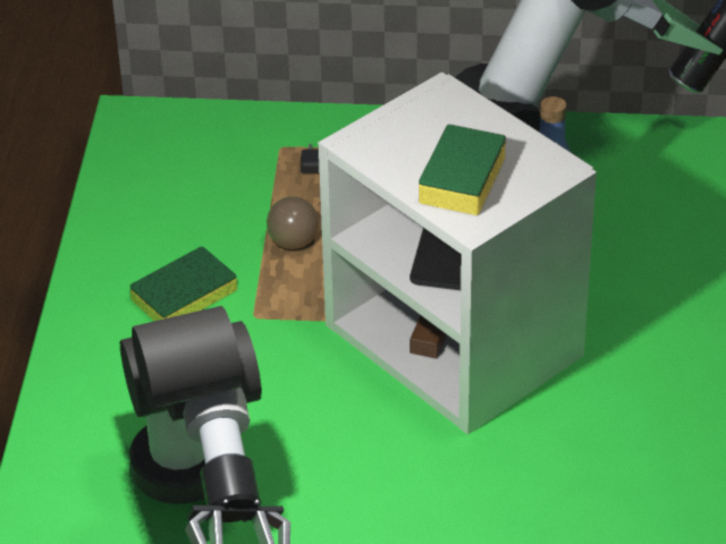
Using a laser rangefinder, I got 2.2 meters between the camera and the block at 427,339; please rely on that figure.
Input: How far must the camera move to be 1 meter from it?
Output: Going by the figure you gave, it's 1.2 meters.
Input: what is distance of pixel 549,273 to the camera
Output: That's 2.1 meters.
